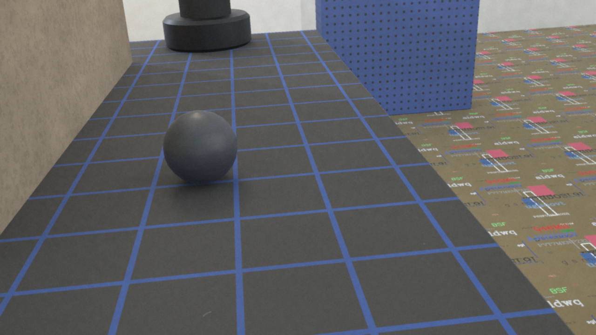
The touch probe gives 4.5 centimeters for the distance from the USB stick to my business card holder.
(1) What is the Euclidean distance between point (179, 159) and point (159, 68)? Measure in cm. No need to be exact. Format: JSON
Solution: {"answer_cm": 31}
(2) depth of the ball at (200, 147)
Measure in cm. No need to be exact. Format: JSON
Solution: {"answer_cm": 29}
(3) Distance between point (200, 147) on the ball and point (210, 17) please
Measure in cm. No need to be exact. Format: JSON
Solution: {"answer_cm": 39}
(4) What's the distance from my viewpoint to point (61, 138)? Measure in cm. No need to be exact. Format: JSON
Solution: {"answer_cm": 37}
